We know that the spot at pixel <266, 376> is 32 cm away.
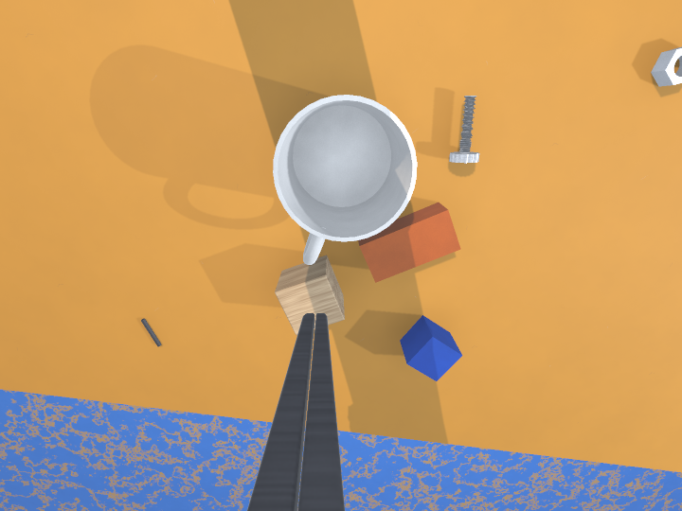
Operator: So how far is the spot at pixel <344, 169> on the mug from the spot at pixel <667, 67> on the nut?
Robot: It comes to 21.7 cm.
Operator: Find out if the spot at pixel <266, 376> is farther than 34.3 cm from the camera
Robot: no
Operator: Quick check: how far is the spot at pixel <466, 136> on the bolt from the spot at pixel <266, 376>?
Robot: Straight line: 26.2 cm.
